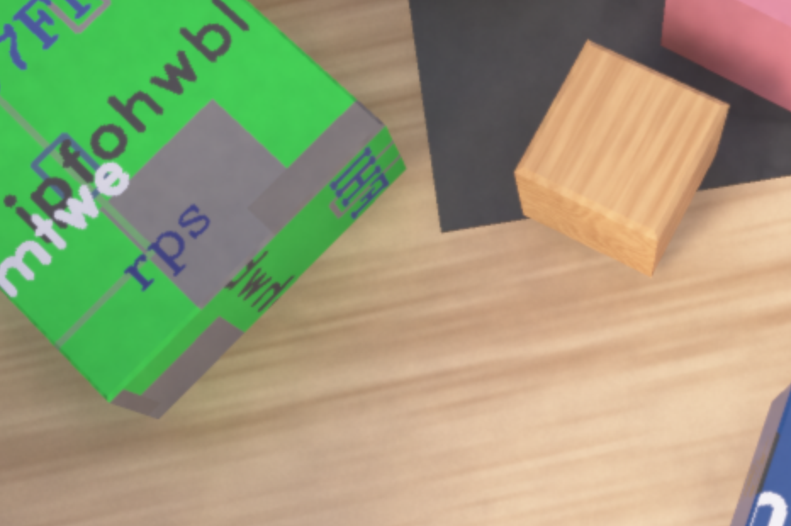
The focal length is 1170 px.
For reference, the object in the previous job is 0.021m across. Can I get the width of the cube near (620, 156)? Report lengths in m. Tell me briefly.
Around 0.031m across.
